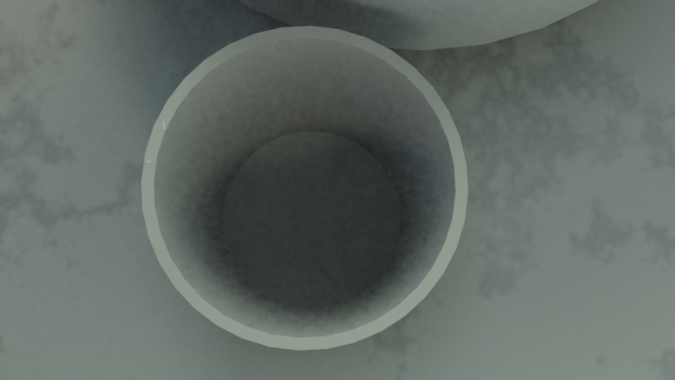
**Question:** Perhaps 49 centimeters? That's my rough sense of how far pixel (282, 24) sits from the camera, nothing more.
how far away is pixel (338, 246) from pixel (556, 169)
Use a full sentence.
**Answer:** The segment joining pixel (556, 169) and pixel (338, 246) has a length of 6.4 centimeters.

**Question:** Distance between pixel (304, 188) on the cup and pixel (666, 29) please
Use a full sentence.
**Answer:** The 3D distance between pixel (304, 188) on the cup and pixel (666, 29) comes to 11 centimeters.

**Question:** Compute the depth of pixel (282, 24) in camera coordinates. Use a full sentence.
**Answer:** The range from the camera to pixel (282, 24) is 58.1 centimeters.

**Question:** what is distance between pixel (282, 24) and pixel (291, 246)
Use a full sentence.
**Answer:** Between pixel (282, 24) and pixel (291, 246), the distance is 6.3 centimeters.

